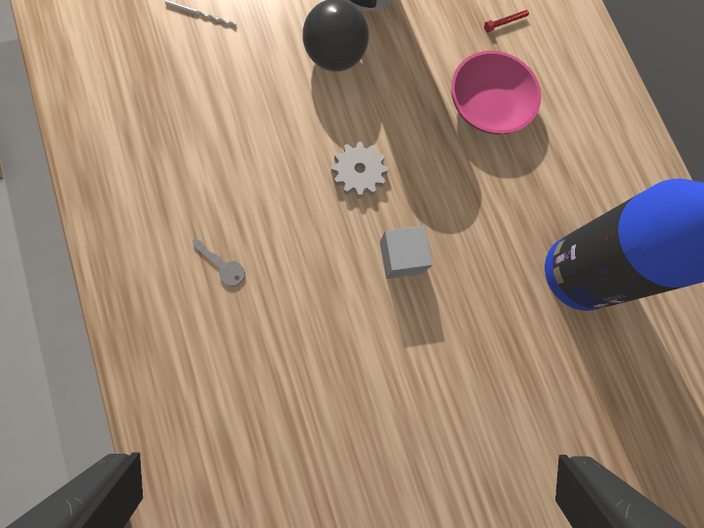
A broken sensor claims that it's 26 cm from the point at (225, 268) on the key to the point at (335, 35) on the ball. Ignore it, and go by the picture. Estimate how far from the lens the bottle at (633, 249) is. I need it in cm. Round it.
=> Approximately 31 cm
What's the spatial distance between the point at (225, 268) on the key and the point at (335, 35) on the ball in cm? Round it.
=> Approximately 21 cm
